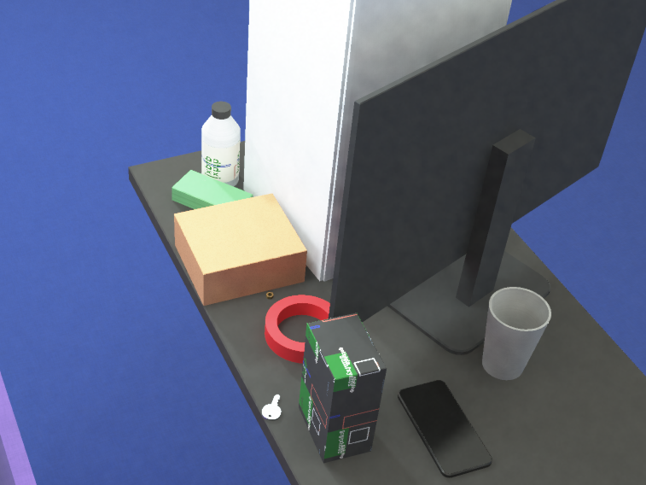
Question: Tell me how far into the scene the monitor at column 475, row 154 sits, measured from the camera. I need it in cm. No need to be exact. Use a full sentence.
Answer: The monitor at column 475, row 154 is at a depth of 127 centimeters.

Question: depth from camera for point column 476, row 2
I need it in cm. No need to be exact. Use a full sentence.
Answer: In camera coordinates, point column 476, row 2 has a depth of 129 centimeters.

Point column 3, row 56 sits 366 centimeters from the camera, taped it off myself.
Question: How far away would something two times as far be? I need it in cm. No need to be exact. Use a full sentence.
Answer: It works out to 732 centimeters.

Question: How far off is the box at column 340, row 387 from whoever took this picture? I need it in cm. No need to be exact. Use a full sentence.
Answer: The range from the camera to the box at column 340, row 387 is 125 centimeters.

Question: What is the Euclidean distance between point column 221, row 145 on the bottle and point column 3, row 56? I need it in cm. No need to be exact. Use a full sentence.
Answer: In the real scene, point column 221, row 145 on the bottle and point column 3, row 56 are separated by 226 centimeters, point to point.

